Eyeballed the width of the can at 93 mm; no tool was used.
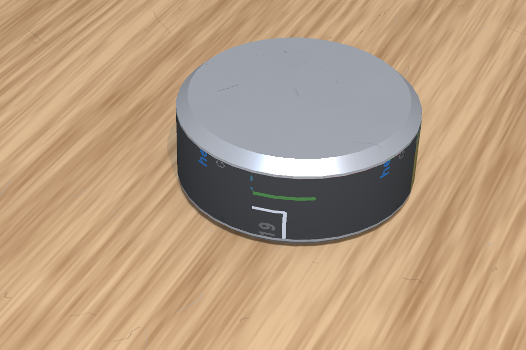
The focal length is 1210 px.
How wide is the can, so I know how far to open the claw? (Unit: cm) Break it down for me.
Distance ≈ 40.7 cm
Edge pixels: (176, 140), (419, 140)
Size in pixels = 419 − 176 = 243 px
Physical size = distance × size in pixels / focal length = 40.7 × 243 / 1210 = 8.2 cm
